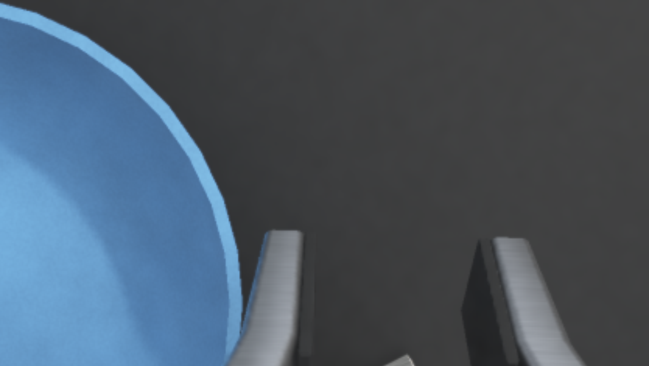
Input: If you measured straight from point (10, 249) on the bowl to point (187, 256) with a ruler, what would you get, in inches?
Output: 2.1in
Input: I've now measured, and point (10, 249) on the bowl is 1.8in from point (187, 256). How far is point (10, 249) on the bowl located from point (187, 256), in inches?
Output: 1.8in
